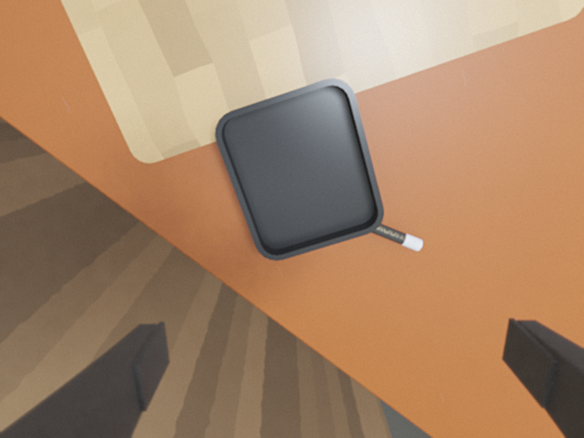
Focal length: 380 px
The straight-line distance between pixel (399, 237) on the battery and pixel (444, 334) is 5 inches.
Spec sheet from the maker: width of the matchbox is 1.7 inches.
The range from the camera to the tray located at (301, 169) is 12 inches.
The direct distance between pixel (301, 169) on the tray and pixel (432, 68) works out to 5 inches.
